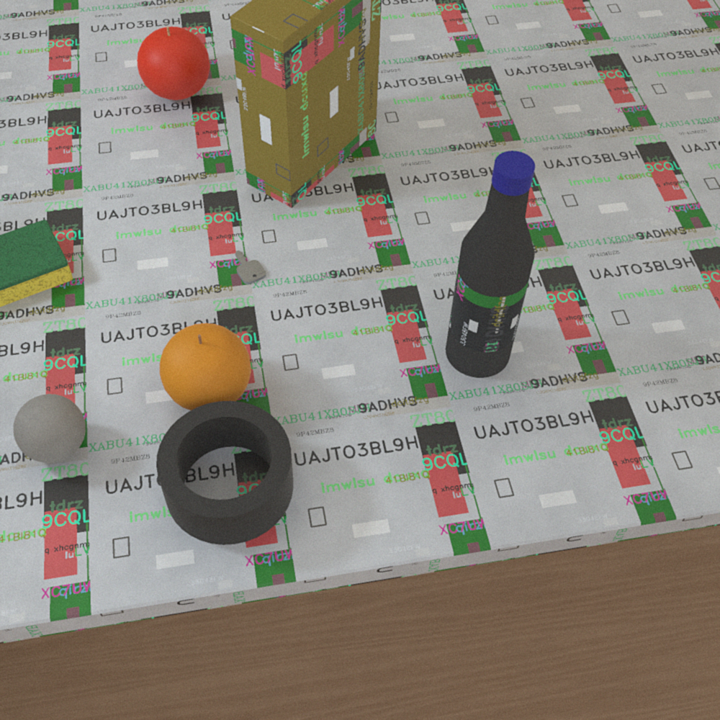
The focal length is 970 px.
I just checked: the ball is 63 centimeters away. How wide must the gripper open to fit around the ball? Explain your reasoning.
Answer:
Distance = 63.0 cm (given)
Edge pixels: (14, 428), (85, 428)
Apparent size = 85 - 14 = 71 px
Real size = distance · apparent size / focal length = 63.0 · 71 / 970 = 4.6 cm
